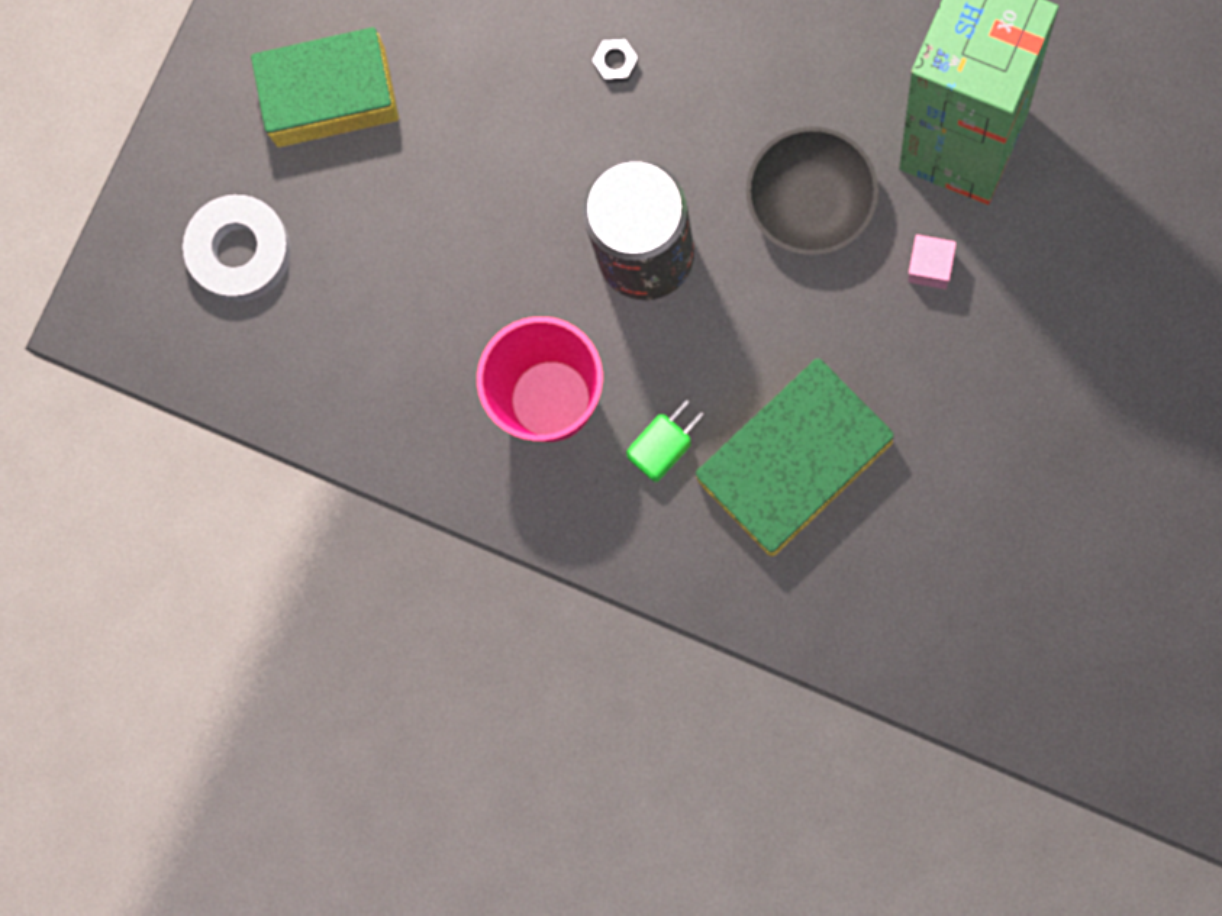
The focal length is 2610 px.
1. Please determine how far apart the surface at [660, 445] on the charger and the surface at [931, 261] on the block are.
Approx. 0.7 ft
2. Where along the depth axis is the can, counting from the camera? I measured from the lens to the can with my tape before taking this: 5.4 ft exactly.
5.4 ft
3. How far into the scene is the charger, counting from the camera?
Approx. 5.7 ft
